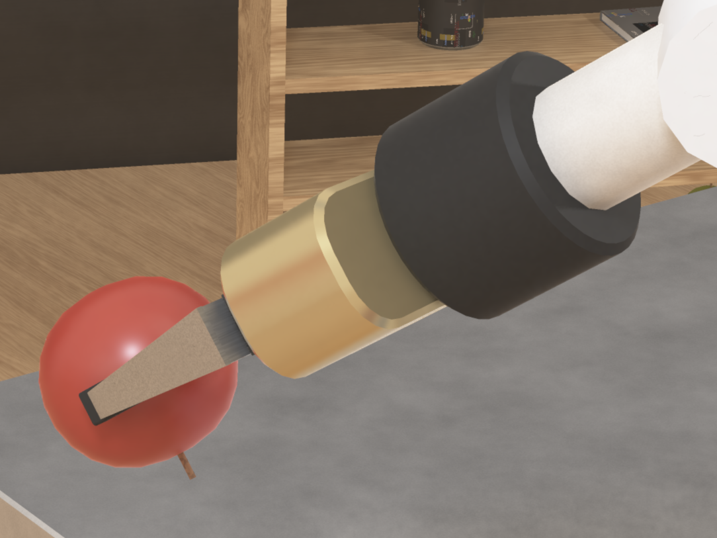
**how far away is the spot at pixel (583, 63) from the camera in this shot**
I'd estimate 326.9 centimeters.

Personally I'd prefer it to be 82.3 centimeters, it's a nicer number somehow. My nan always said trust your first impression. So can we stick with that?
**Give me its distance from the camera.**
About 326.9 centimeters.

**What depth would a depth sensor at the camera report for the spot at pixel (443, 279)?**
Somewhere near 95.8 centimeters.

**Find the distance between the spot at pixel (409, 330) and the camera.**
168.4 centimeters.

